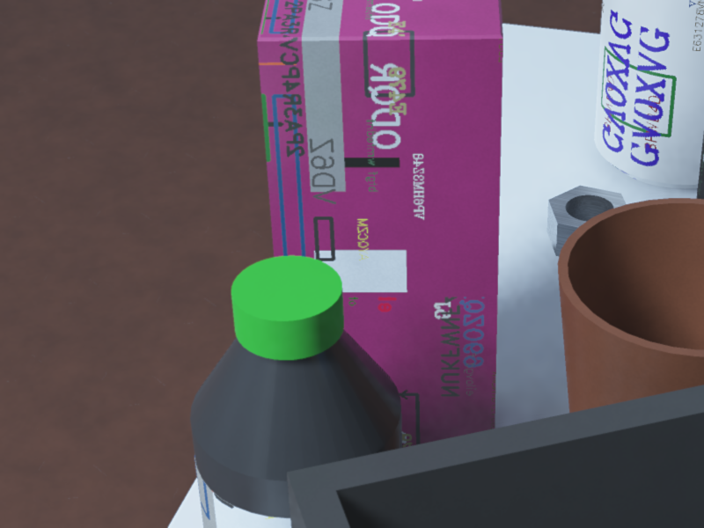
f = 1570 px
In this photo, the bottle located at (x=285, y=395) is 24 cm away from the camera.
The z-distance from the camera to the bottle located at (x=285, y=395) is 24 cm.
